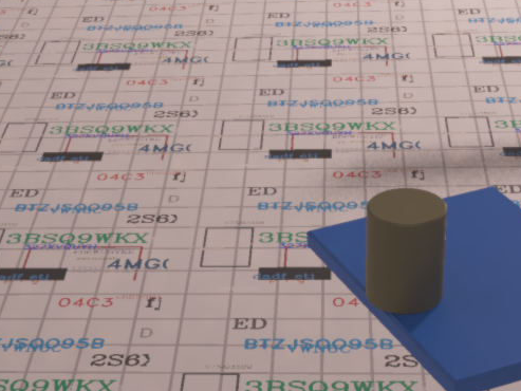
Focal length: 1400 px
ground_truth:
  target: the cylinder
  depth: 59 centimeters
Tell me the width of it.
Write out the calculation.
Distance from the camera = 59.0 cm (your figure)
Edges: (365, 250), (444, 252)
Apparent size = √((444 − 365)² + (252 − 250)²) = 79 px
Real size = distance from the camera × apparent size ÷ focal length = 59.0 × 79 ÷ 1400 = 3.3 cm
